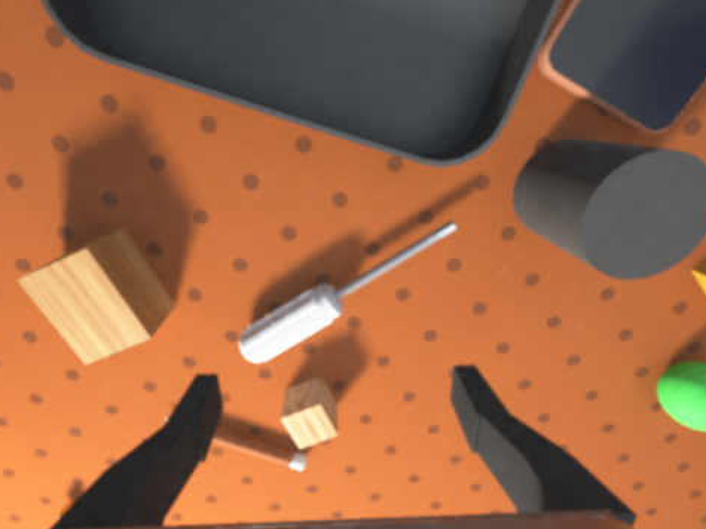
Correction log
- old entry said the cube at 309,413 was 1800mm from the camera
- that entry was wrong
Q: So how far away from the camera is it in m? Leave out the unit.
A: 0.228
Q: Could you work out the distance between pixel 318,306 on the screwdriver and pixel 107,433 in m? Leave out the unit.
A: 0.183
